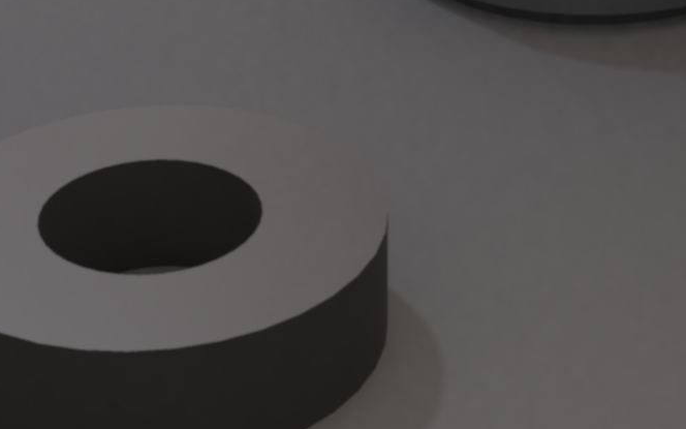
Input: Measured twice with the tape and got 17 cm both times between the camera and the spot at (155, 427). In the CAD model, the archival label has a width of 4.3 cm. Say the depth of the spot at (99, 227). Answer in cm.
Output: approx. 19.8 cm
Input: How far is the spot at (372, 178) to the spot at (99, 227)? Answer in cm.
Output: approx. 3.1 cm
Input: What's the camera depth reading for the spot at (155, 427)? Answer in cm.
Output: 17 cm
